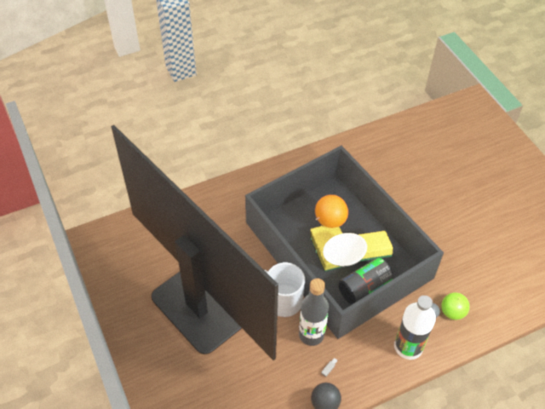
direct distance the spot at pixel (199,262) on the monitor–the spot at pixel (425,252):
0.6m
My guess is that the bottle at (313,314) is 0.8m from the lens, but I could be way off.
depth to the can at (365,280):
1.7m
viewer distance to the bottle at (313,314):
1.6m
